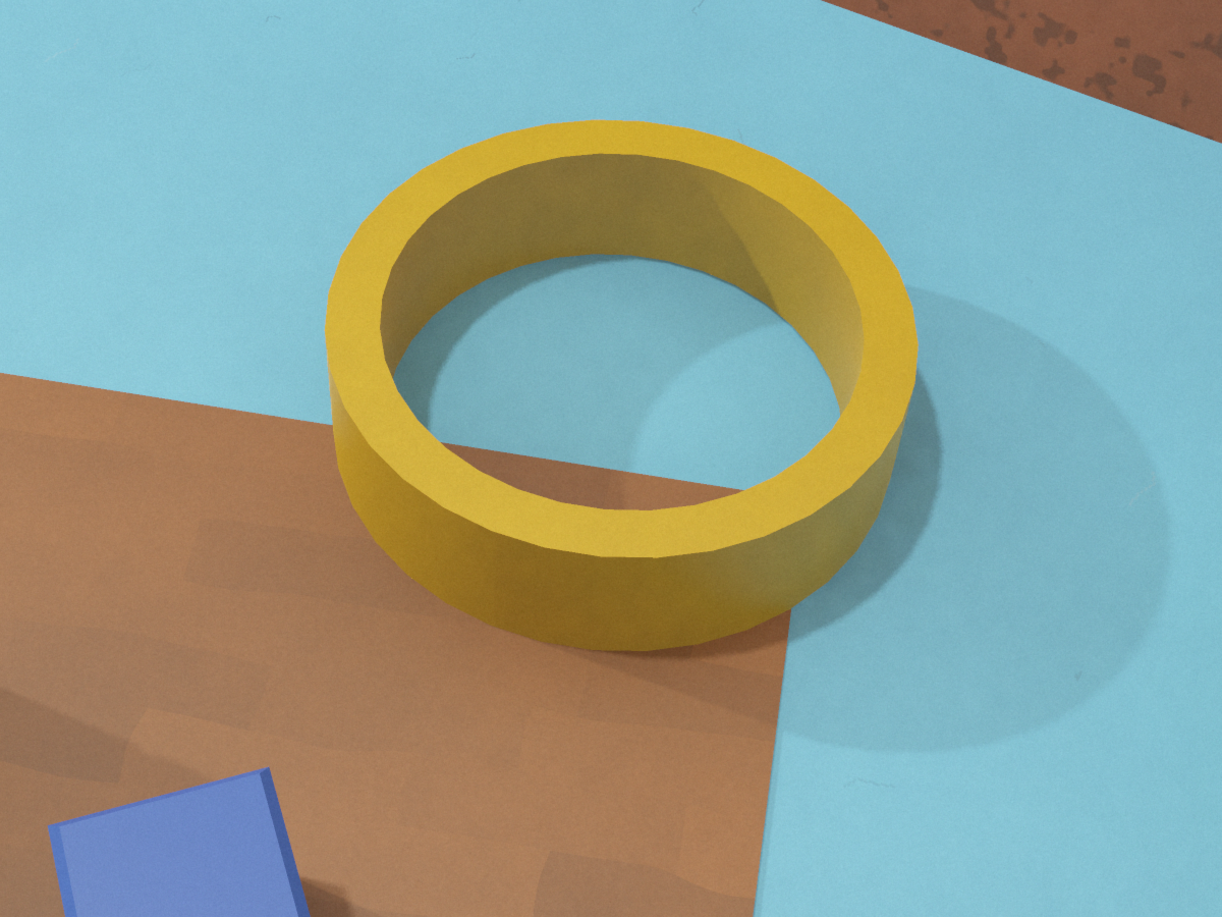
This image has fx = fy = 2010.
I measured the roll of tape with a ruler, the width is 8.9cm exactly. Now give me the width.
8.9cm
